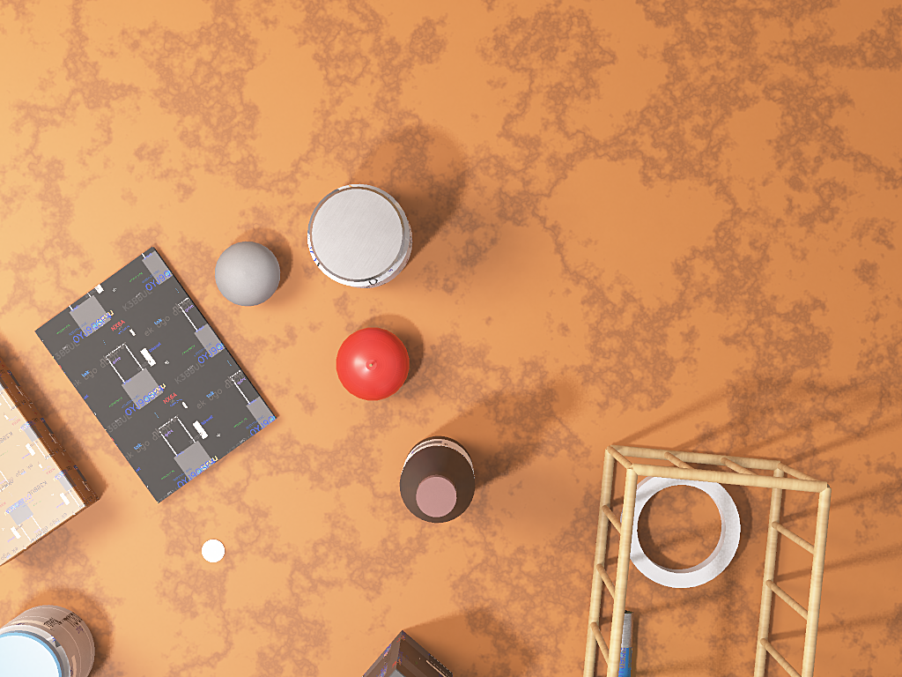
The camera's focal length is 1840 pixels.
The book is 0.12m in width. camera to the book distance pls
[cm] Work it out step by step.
Actual size = 12.0 cm, as given
Opposite edges: (96, 417), (214, 332)
Size in pixels = sqrt((214 - 96)**2 + (417 - 332)**2) = 145 px
Depth = focal length * actual size / size in pixels = 1840 * 12.0 / 145 = 152.3 cm
